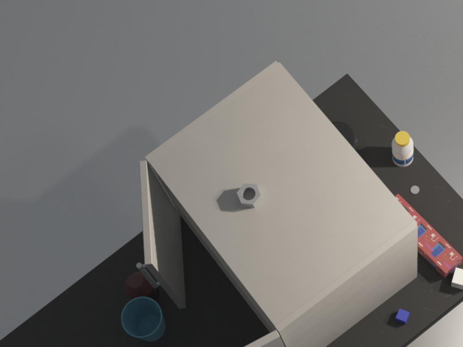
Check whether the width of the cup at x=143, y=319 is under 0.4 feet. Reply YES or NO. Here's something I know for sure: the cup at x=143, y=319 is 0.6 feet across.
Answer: NO
